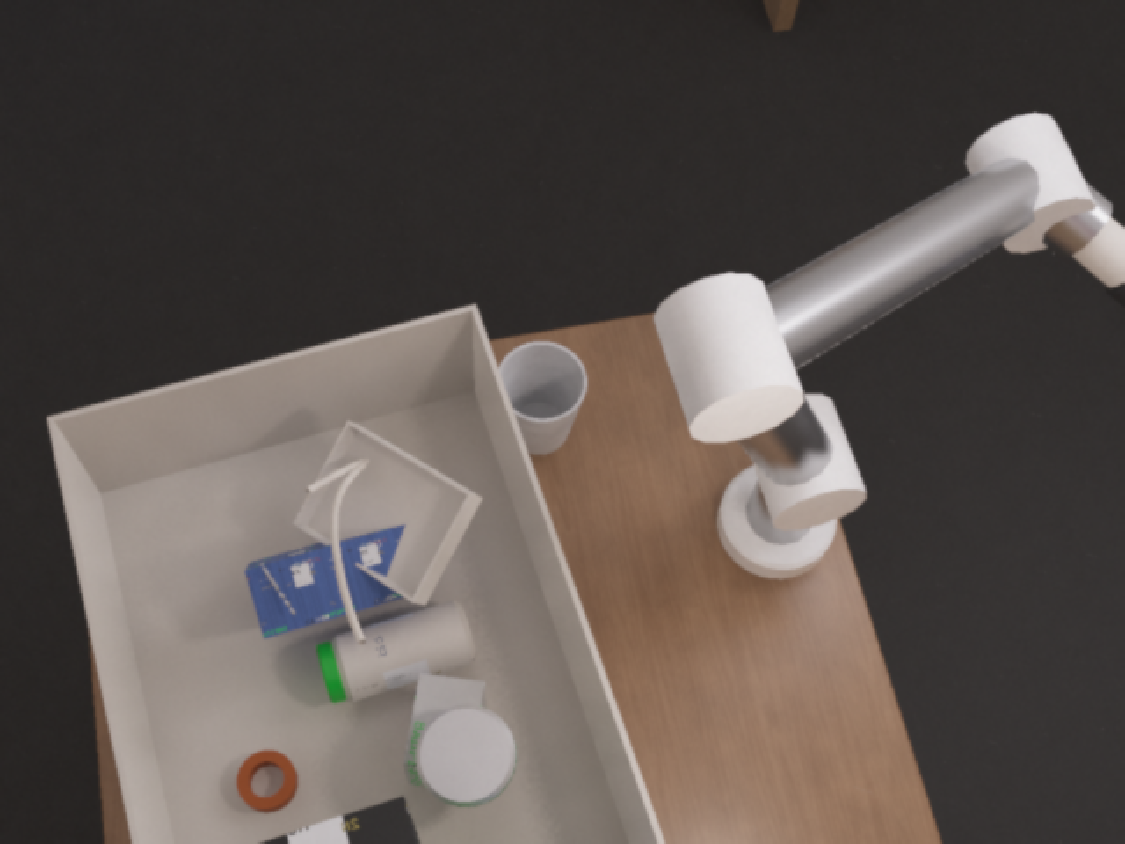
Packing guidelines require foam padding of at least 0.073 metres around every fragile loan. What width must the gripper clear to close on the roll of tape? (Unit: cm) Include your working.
Distance ≈ 130.0 cm
Opposite edges: (238, 780), (297, 780)
Size in pixels = 297 - 238 = 59 px
Focal length ≈ 1440 px
True size = distance × size in pixels / focal length = 130.0 × 59 / 1440 = 5.3 cm
